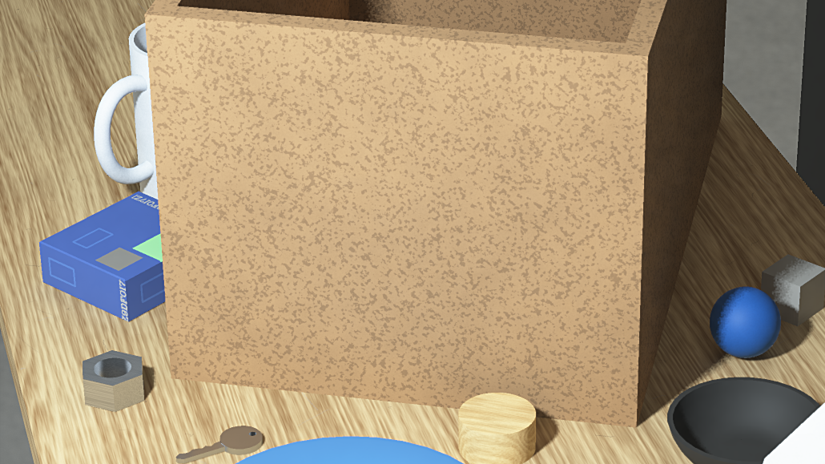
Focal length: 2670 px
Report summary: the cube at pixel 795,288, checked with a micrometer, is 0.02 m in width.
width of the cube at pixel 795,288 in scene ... 0.02 m
